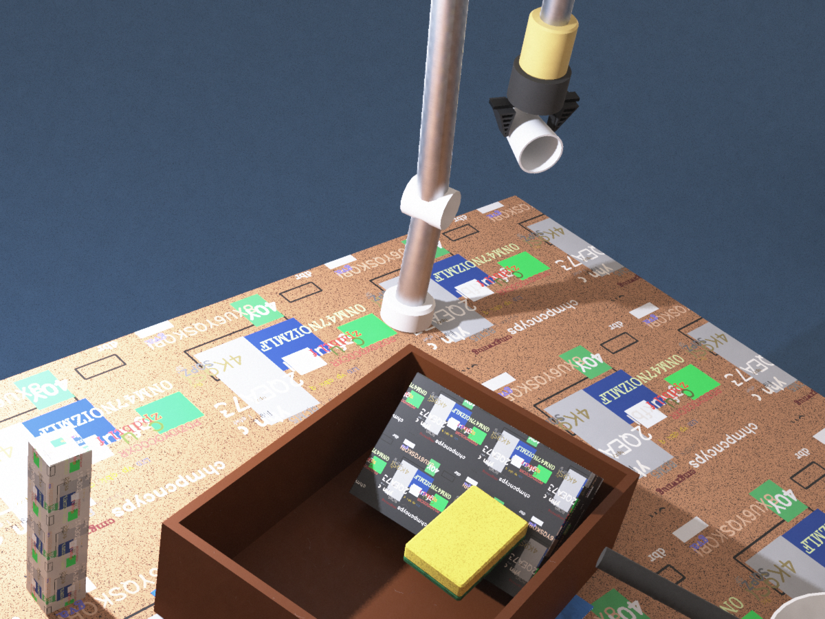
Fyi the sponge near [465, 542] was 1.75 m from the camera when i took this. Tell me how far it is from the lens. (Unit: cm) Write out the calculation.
Distance from the camera = 175.0 cm (given)
No estimate is needed, so the answer is 175.0 cm.
